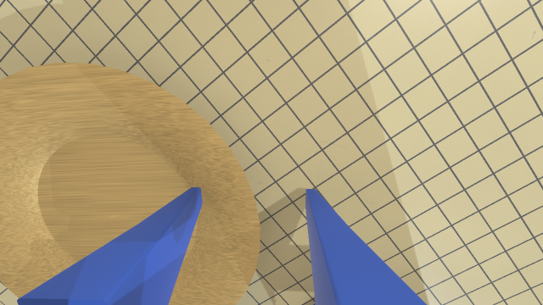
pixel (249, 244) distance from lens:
134 millimeters
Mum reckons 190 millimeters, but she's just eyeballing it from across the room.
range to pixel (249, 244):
134 millimeters
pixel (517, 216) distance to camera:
133 millimeters
